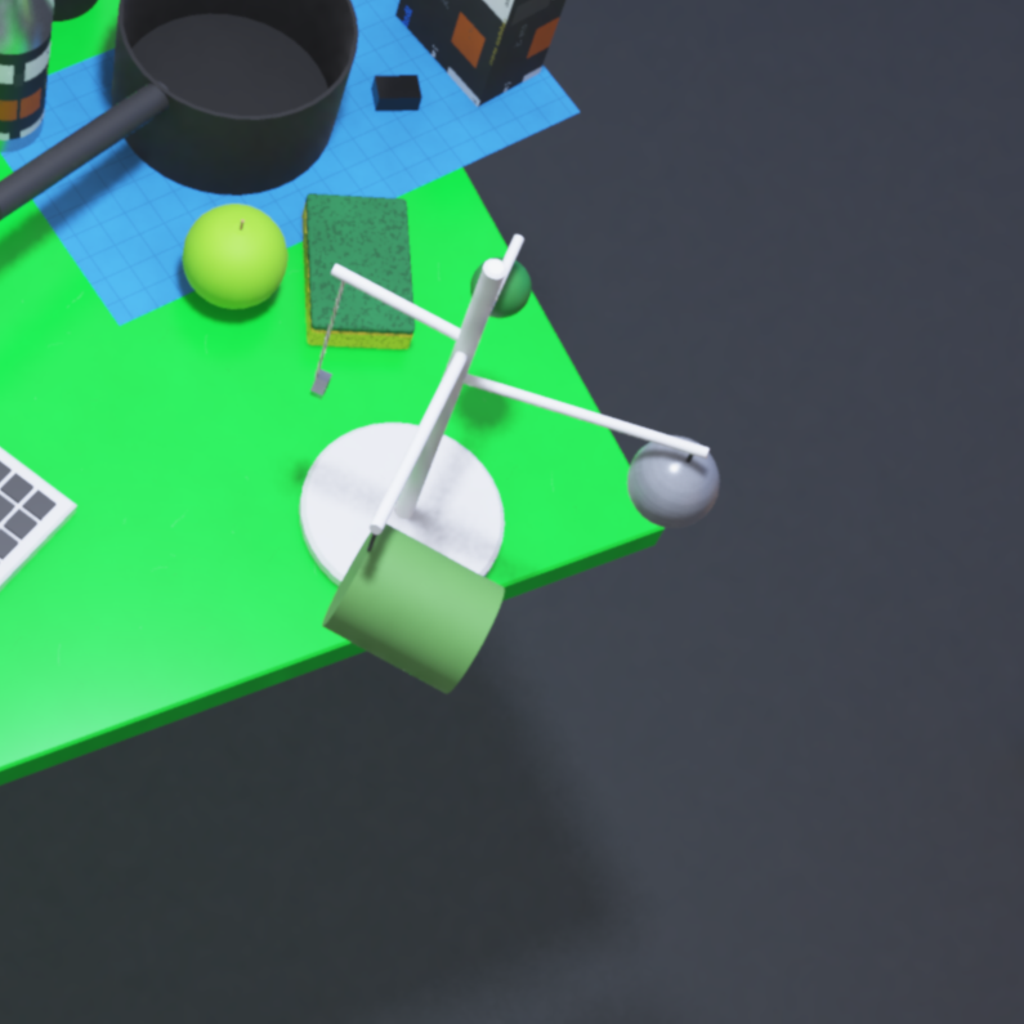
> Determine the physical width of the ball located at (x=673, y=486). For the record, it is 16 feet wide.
It looks closer to 0.2 feet, so I'd double-check that 16 feet.
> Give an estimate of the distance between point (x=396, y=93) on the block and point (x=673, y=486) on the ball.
about 1.6 feet
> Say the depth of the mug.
about 4.7 feet
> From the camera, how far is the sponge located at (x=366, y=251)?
about 5.8 feet
